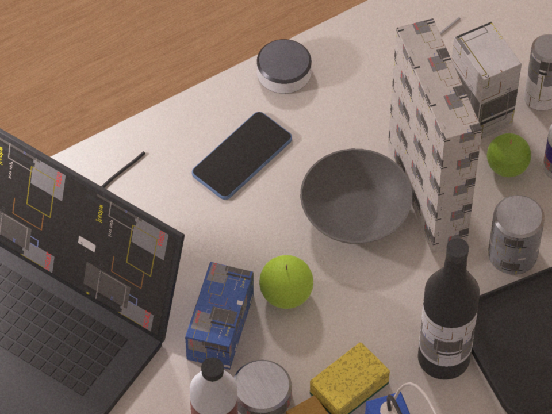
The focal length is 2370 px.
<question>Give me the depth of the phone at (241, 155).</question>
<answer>roughly 3.6 meters</answer>
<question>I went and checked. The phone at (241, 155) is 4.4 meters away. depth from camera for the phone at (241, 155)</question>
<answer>4.4 meters</answer>
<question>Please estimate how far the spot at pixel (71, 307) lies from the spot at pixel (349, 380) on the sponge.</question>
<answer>roughly 0.5 meters</answer>
